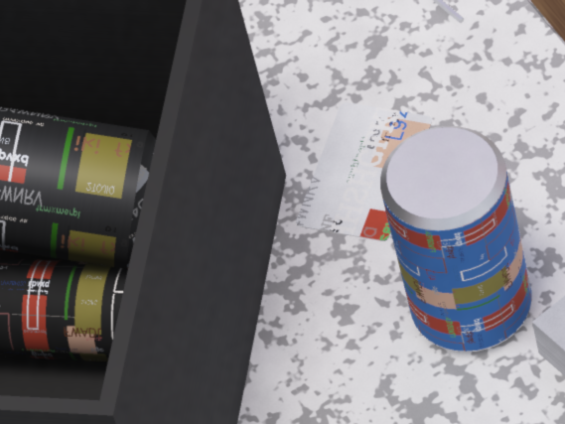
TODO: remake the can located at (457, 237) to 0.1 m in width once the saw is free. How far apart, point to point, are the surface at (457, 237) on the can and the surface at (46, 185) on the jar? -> Roughly 0.22 m.
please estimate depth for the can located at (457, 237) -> Roughly 2.35 m.
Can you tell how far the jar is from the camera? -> Roughly 2.4 m.
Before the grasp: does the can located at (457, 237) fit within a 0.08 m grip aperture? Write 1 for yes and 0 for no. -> 1
